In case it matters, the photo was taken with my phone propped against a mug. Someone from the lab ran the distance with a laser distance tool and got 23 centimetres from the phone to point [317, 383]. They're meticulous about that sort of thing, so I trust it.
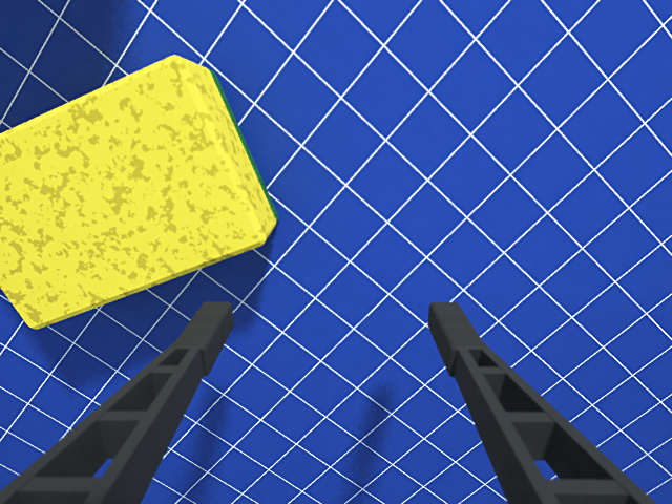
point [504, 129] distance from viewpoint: 18.2 centimetres.
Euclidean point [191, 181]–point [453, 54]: 12.9 centimetres.
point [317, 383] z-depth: 23 centimetres.
